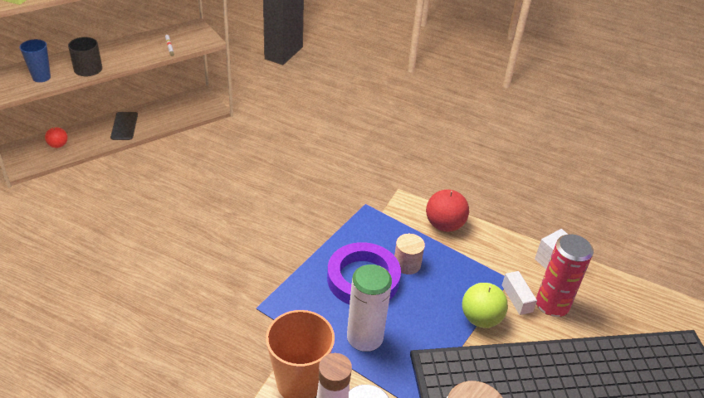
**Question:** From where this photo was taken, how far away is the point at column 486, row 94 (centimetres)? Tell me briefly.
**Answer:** I'd estimate 281.4 centimetres.

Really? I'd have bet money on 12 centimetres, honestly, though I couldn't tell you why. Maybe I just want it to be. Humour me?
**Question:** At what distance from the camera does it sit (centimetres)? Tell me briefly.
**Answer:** That's 281.4 centimetres.

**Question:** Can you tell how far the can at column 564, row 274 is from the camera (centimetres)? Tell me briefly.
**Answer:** 104.5 centimetres.

